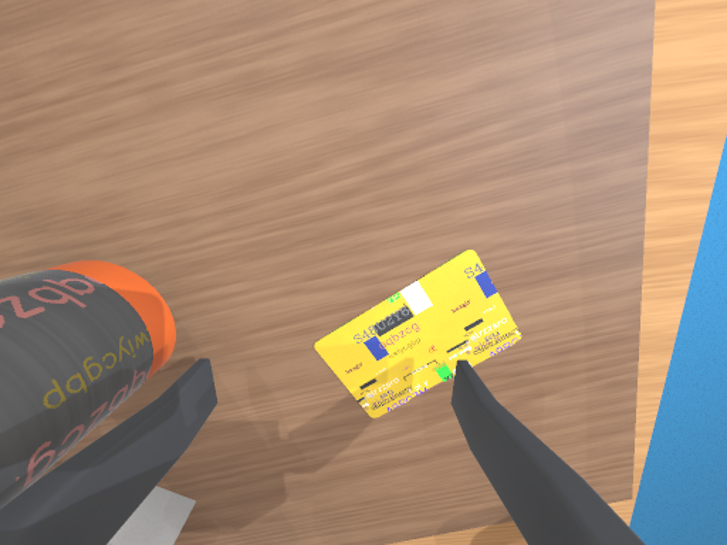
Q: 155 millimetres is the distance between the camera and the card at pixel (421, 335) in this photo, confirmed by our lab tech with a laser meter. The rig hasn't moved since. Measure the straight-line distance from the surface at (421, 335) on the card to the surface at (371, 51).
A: 138 millimetres.
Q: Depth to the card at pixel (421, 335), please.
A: 155 millimetres.
